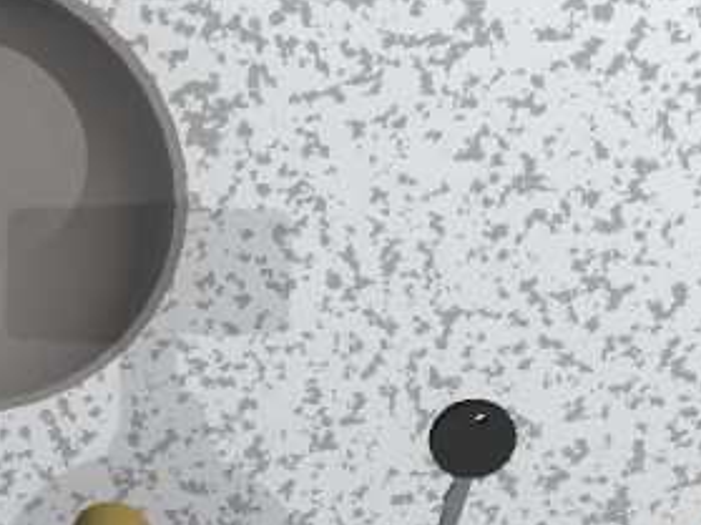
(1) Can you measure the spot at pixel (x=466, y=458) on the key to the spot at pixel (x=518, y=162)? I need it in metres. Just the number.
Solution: 0.092
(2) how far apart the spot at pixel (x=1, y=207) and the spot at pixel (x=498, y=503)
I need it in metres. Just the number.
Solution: 0.177
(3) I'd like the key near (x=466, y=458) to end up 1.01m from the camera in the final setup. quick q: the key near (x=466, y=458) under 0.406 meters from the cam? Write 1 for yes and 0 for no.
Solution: 1
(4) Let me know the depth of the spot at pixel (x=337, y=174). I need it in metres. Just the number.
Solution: 0.289
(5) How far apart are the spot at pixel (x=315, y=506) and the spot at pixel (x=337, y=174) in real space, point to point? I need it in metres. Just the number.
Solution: 0.107
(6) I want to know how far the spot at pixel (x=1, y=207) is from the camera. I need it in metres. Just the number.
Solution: 0.273
